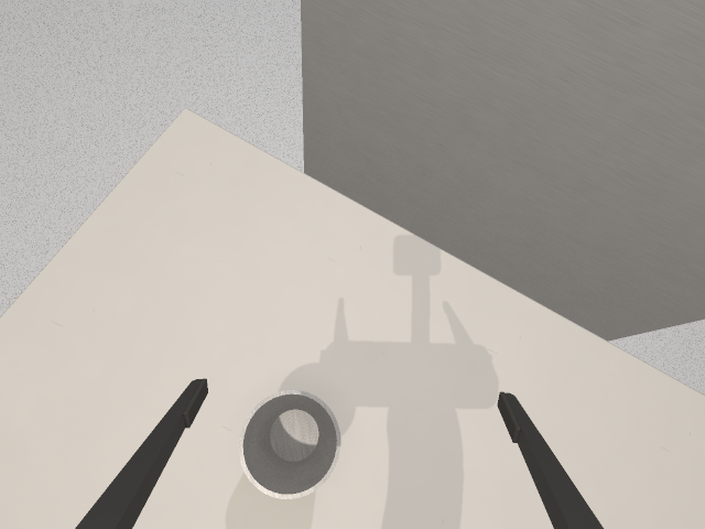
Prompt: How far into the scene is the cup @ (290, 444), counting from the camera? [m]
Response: about 0.395 m

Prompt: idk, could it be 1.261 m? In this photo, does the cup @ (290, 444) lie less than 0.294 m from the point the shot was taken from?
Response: no

